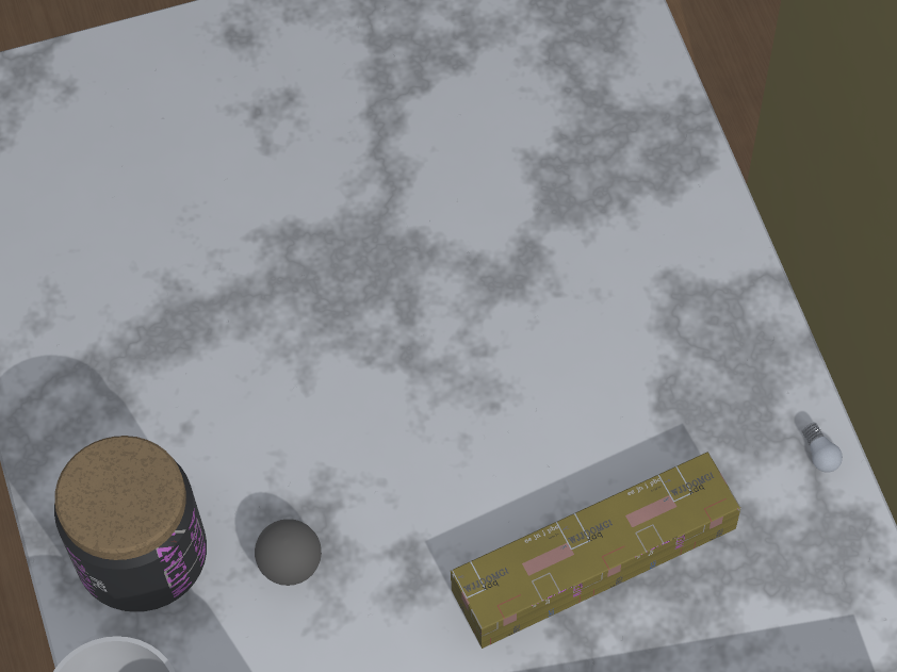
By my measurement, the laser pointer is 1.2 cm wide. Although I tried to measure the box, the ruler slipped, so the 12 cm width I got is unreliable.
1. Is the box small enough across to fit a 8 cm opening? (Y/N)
Y.
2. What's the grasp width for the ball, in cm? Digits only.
4
